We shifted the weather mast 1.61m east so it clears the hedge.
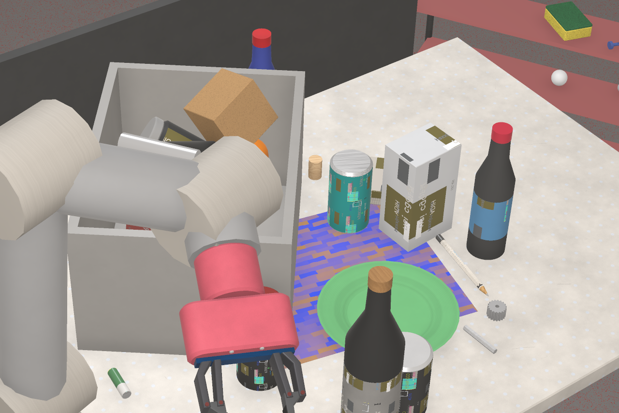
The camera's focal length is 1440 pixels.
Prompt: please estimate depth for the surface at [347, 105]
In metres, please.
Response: Approximately 2.52m

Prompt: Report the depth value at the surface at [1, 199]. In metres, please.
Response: Approximately 1.5m

